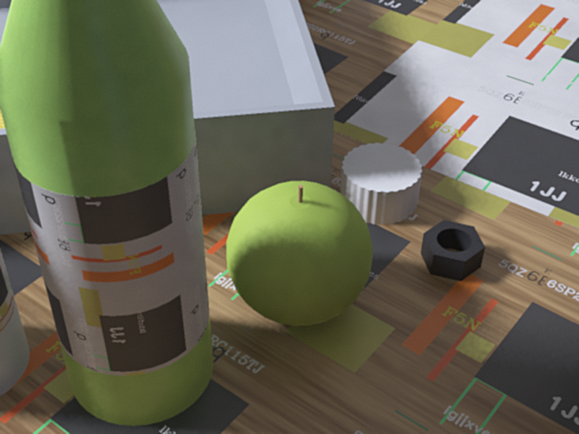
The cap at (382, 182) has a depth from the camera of 54.3 cm.
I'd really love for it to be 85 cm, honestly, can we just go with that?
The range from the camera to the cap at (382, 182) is 54.3 cm.
